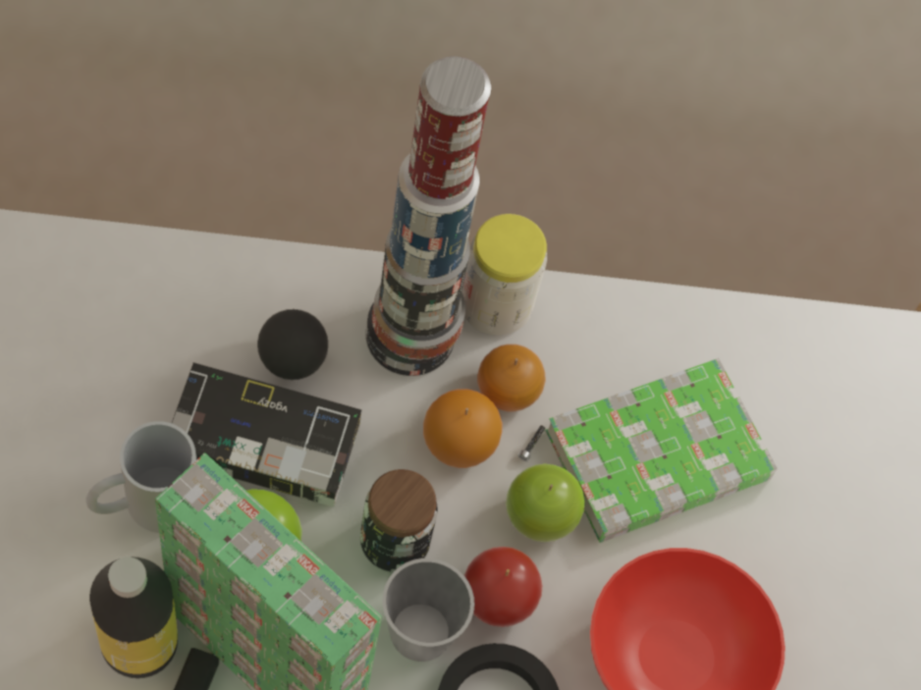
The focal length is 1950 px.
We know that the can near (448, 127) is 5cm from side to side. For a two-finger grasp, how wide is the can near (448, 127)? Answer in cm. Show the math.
True size ≈ 5.0 cm (given)
No estimate is needed, so the answer is 5.0 cm.
